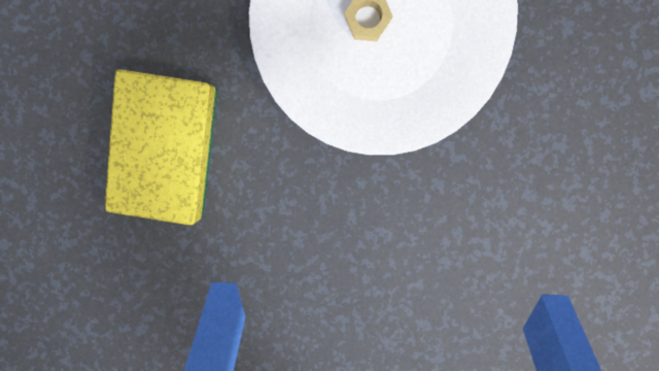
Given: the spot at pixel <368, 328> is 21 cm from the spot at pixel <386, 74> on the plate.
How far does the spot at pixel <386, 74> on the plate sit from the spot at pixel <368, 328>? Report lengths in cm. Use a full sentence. The distance from the spot at pixel <386, 74> on the plate to the spot at pixel <368, 328> is 21 cm.
